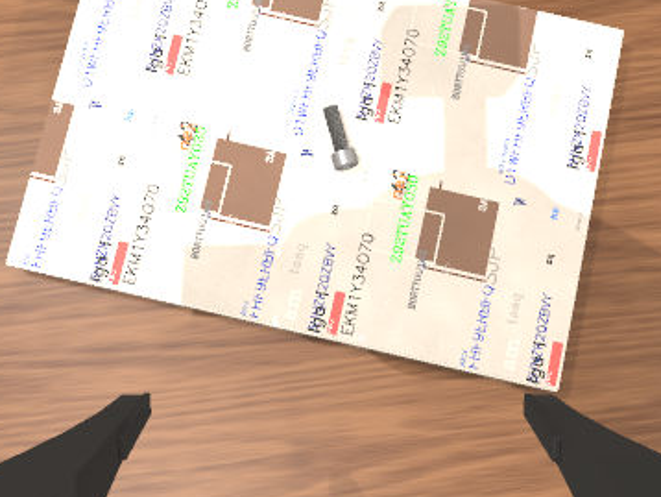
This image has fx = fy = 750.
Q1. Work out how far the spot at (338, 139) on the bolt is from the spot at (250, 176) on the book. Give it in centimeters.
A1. 3.6 centimetres

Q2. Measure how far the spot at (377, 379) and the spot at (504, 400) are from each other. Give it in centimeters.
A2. 5 centimetres

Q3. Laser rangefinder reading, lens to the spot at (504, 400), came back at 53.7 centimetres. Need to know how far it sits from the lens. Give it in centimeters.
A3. 53.7 centimetres

